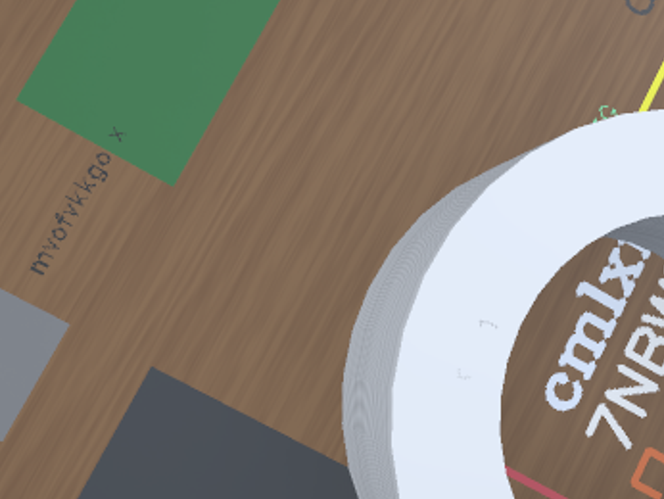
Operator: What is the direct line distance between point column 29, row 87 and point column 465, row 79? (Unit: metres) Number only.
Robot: 0.093
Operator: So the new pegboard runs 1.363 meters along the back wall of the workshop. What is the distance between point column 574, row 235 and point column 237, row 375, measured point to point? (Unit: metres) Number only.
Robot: 0.079
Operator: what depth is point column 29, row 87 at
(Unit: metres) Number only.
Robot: 0.227
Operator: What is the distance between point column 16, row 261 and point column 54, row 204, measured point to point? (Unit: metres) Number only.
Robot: 0.014
